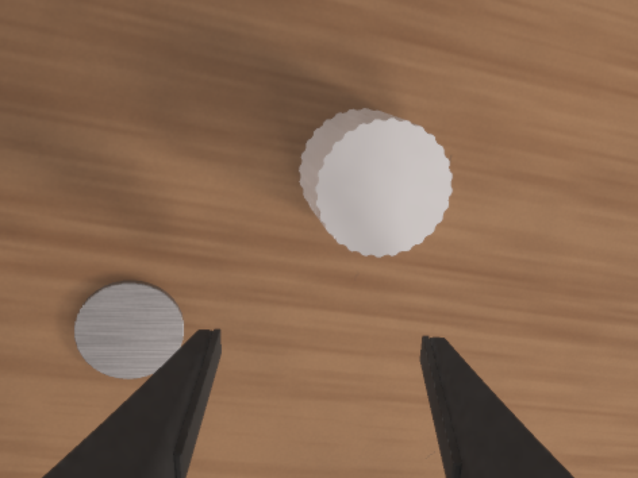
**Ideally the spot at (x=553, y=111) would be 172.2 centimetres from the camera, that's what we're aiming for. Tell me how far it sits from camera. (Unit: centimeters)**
Approximately 13.9 cm

